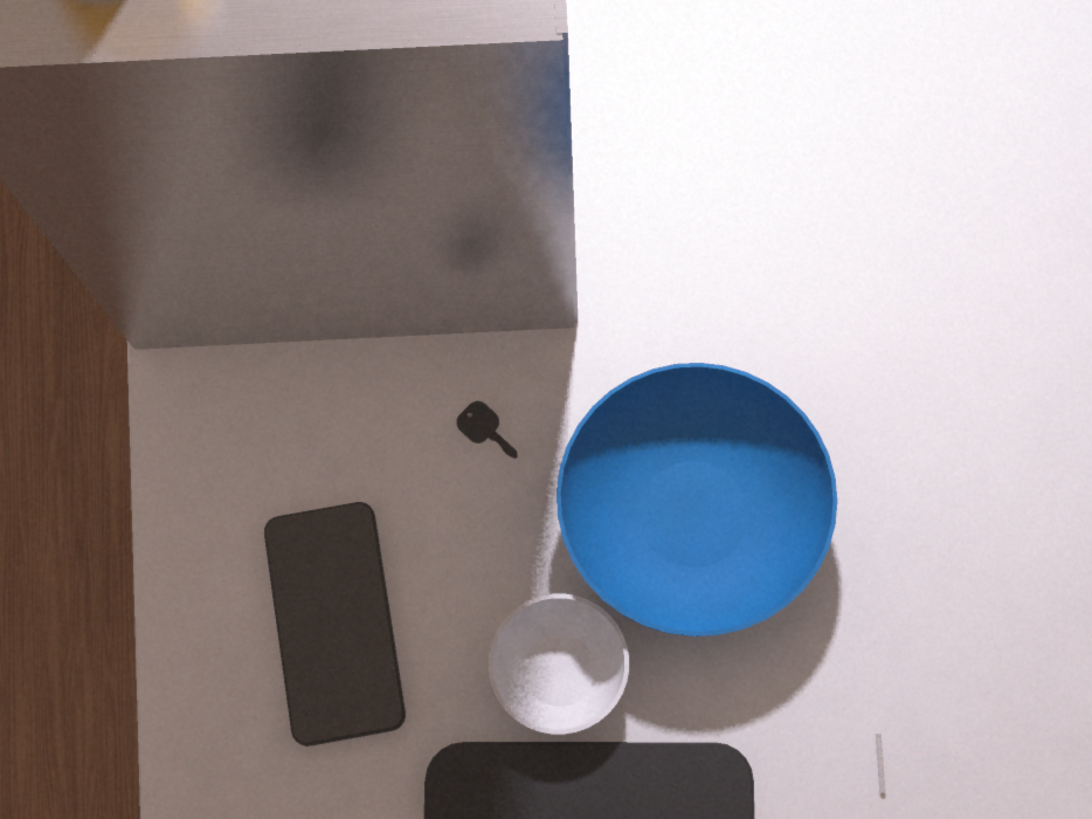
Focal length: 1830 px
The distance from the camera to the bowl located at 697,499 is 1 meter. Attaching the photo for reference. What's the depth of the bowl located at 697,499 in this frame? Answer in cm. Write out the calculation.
Distance from the camera = 100.0 cm (as stated)
No estimate is needed, so the answer is 100.0 cm.
